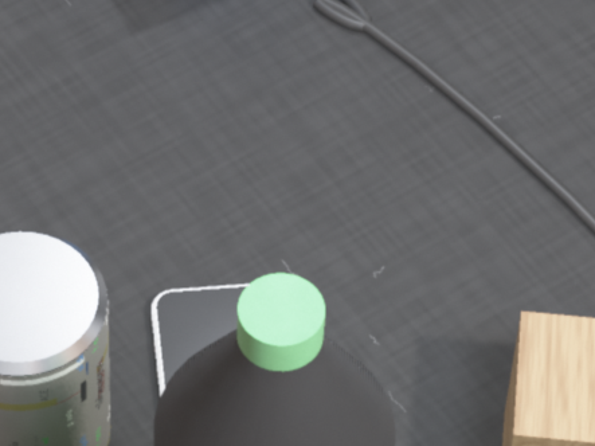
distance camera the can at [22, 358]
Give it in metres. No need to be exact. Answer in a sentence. The can at [22, 358] has a depth from the camera of 1.4m.
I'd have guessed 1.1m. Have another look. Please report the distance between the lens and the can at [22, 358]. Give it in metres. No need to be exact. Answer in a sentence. The depth of the can at [22, 358] is 1.4m.
